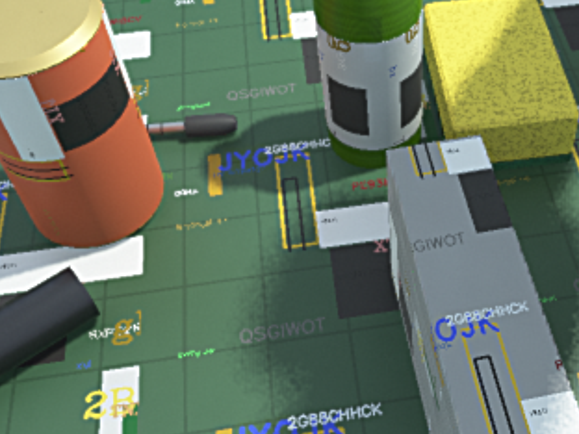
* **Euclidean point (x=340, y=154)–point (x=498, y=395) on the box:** 21 cm
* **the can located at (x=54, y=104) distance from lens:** 37 cm
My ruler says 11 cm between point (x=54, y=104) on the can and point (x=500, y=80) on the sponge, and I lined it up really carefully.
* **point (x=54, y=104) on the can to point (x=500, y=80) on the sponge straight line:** 11 cm
